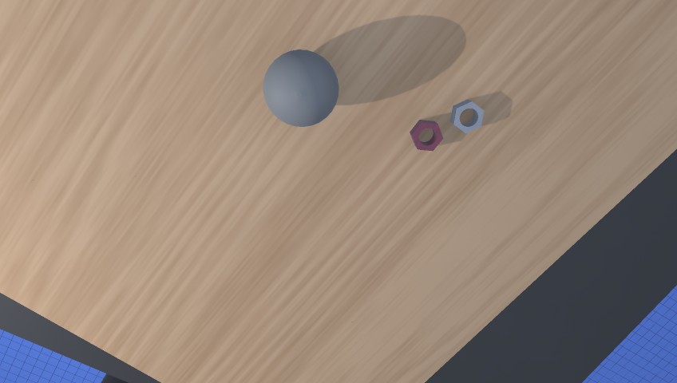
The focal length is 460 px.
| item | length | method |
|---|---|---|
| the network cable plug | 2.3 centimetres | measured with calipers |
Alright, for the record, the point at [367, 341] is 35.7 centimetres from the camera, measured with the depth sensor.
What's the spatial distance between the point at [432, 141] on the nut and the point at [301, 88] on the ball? 9.8 centimetres
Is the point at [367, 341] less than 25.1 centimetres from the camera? No
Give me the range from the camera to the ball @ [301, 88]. 24.6 centimetres
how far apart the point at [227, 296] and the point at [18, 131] 17.4 centimetres
